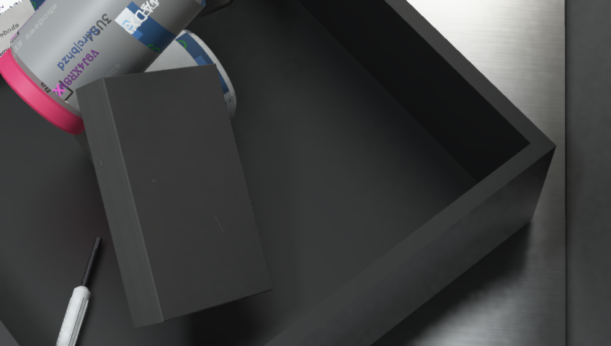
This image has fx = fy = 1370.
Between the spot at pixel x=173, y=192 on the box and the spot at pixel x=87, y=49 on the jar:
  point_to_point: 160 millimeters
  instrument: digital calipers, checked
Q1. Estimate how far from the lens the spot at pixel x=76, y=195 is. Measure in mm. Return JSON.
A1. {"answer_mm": 1509}

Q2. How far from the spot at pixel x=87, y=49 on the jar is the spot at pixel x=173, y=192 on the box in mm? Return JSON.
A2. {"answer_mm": 160}

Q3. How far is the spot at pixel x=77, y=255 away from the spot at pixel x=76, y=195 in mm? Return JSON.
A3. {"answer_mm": 73}

